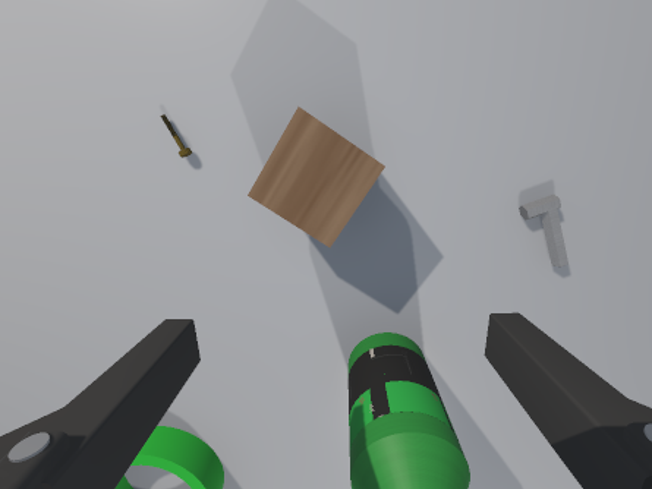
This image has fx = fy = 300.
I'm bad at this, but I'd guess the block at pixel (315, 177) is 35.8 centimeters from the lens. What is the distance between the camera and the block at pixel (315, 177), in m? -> 0.138 meters
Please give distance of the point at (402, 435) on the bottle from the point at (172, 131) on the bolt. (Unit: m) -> 0.2 meters
